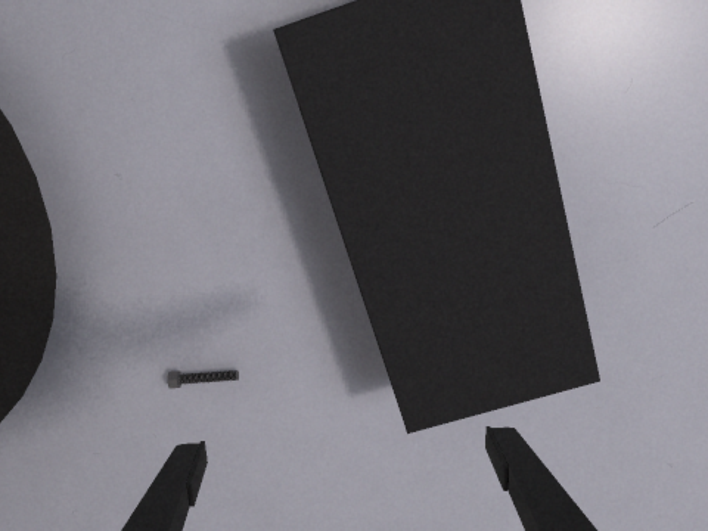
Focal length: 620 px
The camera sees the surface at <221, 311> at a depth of 11.1 inches.
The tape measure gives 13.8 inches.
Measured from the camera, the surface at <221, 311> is 13.8 inches away.
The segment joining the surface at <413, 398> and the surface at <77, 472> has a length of 8.9 inches.
